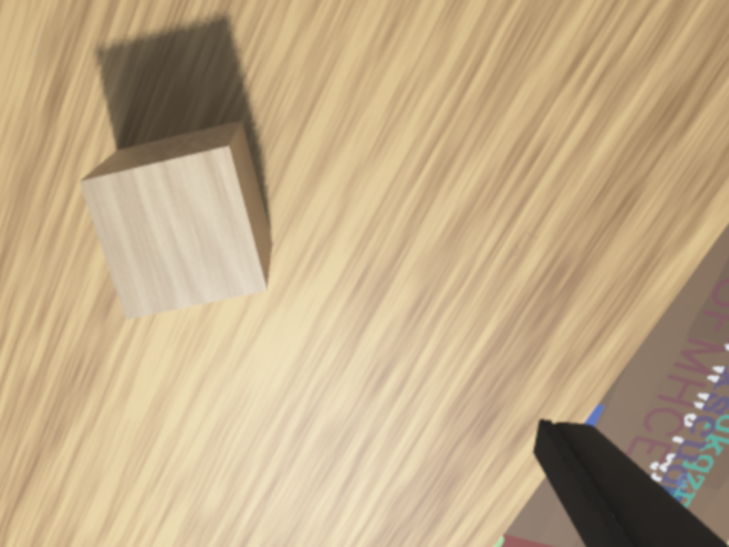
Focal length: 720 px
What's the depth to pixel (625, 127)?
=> About 196 millimetres.
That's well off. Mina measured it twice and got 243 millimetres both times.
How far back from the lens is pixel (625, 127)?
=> 243 millimetres.
